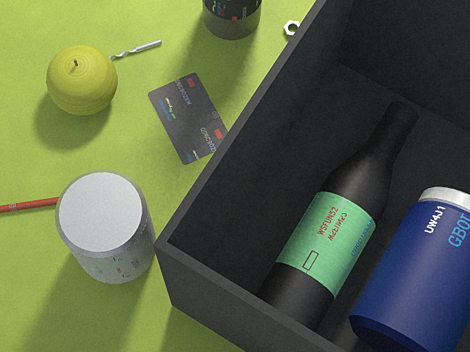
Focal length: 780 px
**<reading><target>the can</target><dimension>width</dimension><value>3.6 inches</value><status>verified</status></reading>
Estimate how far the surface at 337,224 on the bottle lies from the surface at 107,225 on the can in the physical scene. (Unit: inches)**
10.2

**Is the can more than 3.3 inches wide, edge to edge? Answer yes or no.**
yes

